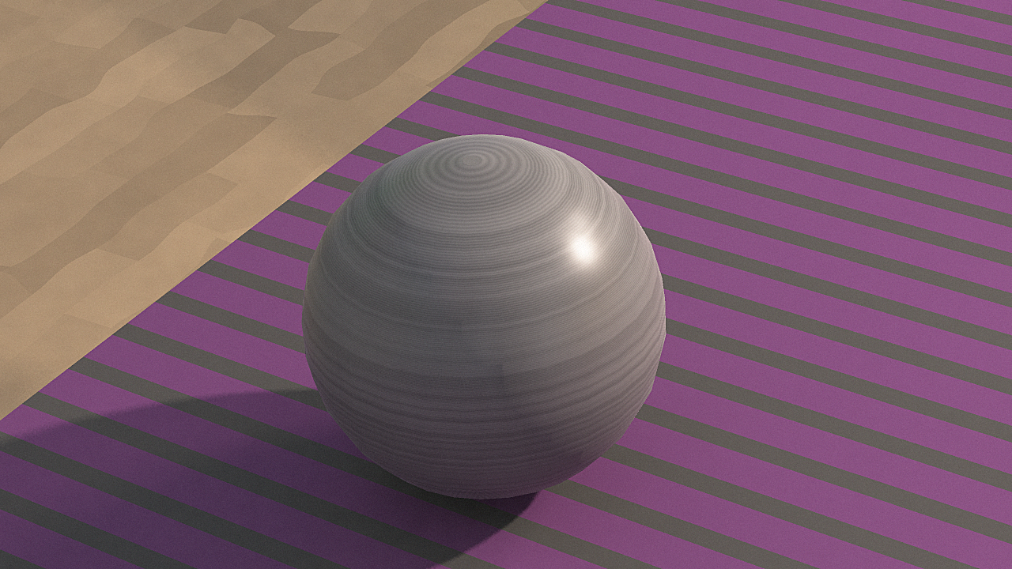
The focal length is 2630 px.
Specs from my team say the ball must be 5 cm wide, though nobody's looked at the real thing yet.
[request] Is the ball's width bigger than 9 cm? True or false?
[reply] False
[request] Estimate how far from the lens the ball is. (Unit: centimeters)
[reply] ~45 cm
